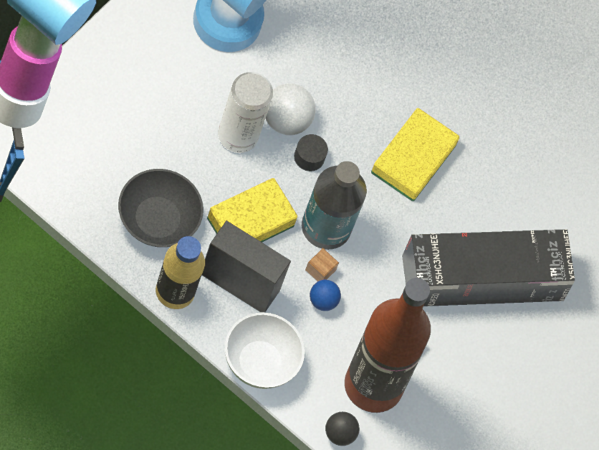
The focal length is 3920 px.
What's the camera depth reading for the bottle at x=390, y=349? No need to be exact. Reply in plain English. About 16 ft.
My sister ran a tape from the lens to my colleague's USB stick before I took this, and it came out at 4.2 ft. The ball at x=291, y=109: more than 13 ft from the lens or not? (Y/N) Y
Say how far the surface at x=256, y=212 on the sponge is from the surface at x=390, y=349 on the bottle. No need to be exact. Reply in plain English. Roughly 1 ft in a straight line.
